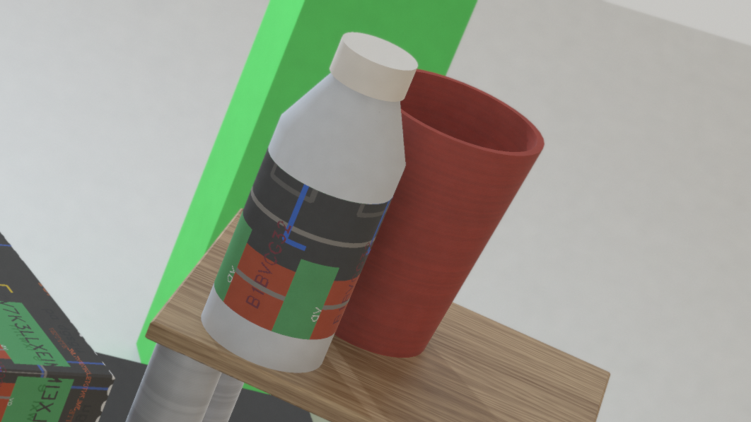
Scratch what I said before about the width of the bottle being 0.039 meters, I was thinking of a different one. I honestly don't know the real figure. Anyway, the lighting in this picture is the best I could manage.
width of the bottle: 0.05 meters
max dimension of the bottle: 0.131 meters
